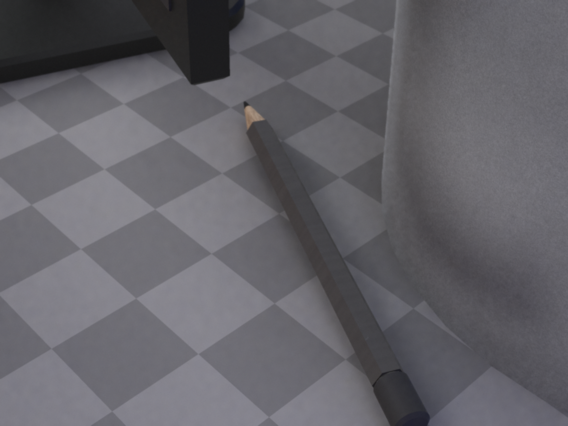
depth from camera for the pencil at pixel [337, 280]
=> The camera is 0.249 m from the pencil at pixel [337, 280].
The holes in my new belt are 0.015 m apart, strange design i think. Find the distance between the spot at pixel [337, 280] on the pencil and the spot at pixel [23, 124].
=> It's about 0.137 m.
